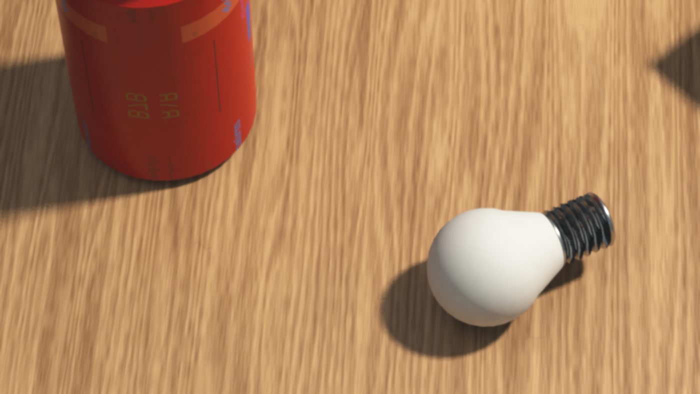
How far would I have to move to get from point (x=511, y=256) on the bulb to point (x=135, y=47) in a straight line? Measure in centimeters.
Around 17.8 centimetres, point to point.
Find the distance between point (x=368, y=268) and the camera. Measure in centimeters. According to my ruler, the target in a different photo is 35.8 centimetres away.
It's roughly 99.6 centimetres from the lens.
